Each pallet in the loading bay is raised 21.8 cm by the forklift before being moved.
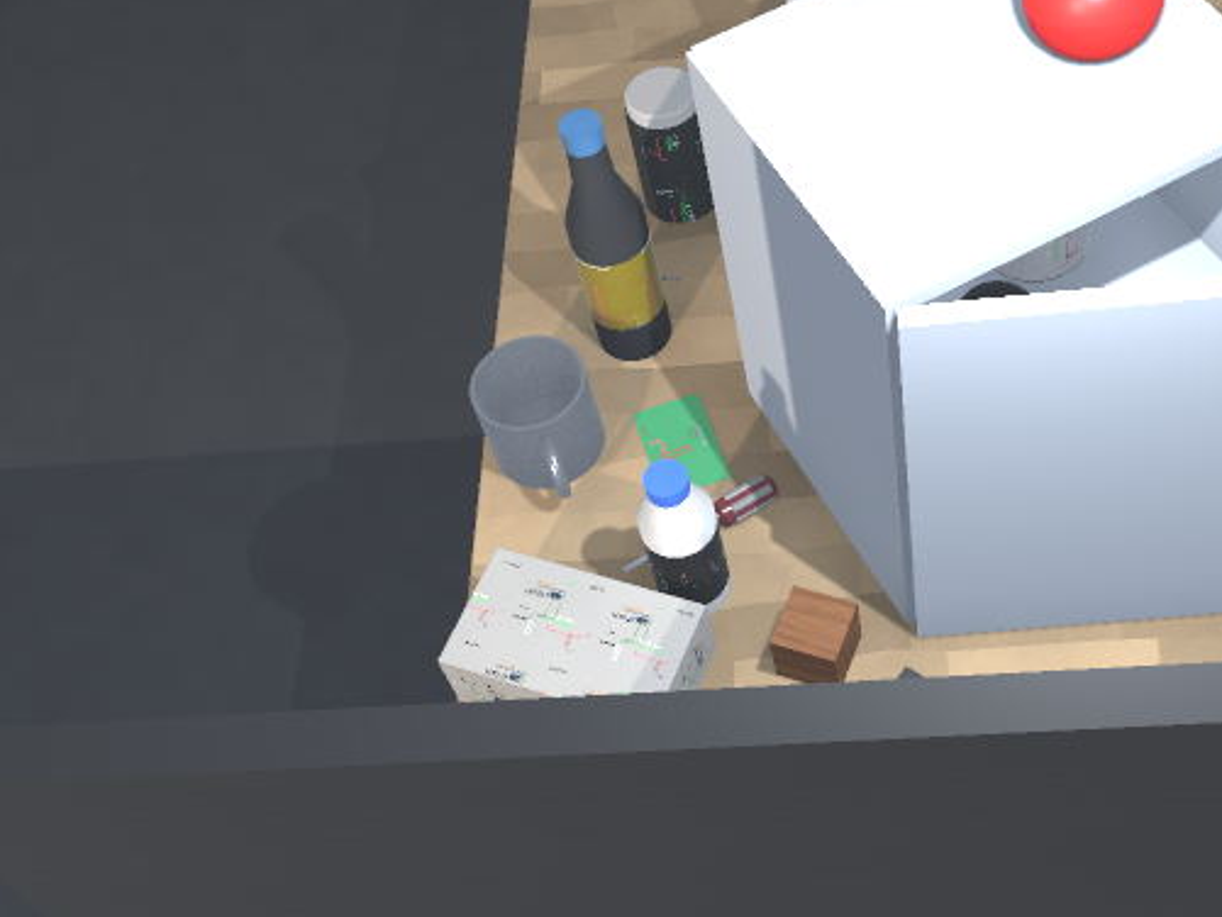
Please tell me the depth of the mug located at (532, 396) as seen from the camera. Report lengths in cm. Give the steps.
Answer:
Physical span: about 8.2 cm
Edges: (486, 437), (593, 401)
Apparent span = sqrt((593 - 486)^2 + (437 - 401)^2) = 113 px
Focal length: about 1680 px
Depth = focal length * physical span / apparent span = 1680 * 8.2 / 113 = 121.9 cm
